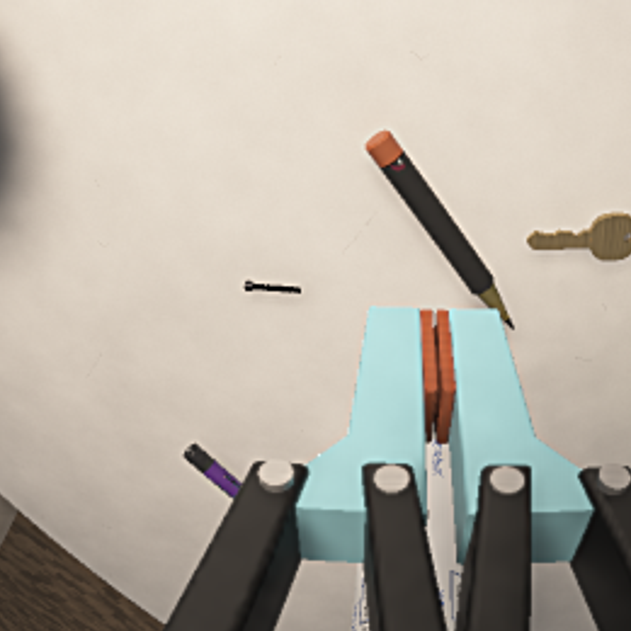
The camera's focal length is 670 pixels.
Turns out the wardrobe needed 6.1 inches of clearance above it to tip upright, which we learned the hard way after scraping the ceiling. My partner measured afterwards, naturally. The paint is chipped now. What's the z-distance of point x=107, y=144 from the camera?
10.1 inches
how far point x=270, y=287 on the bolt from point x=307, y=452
4.2 inches
